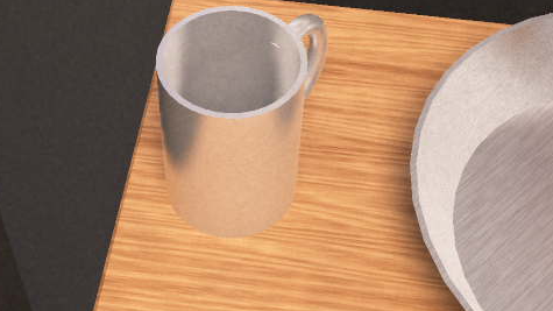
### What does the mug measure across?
2.5in.

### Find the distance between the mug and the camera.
16.9in.

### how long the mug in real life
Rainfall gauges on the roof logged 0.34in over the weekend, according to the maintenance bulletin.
4.5in.

